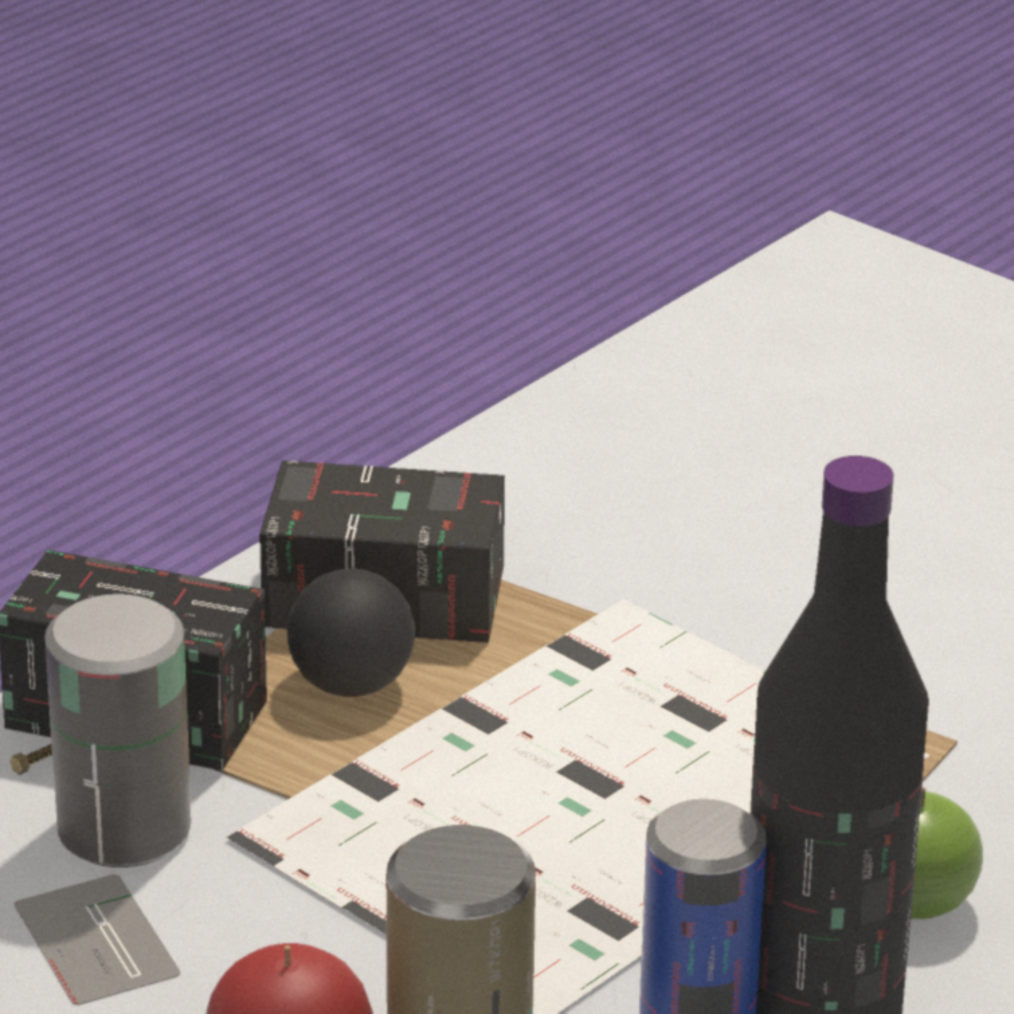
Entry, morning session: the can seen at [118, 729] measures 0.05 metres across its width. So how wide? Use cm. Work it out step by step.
True span: about 5.0 cm (your figure)
So the width is 5.0 cm.
